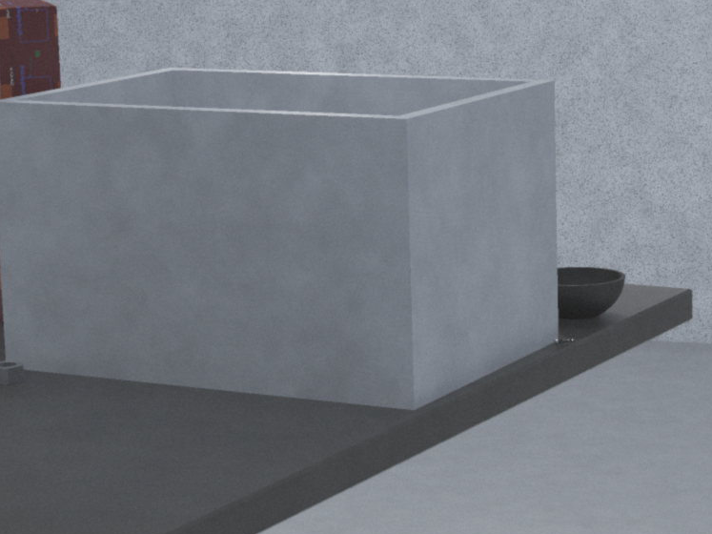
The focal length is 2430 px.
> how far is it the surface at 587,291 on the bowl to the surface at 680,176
about 10.3 feet
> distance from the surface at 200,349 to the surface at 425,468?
about 8 feet
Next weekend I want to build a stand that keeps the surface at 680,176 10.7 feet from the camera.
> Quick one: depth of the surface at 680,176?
about 17 feet
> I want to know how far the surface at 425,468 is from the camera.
about 14.1 feet
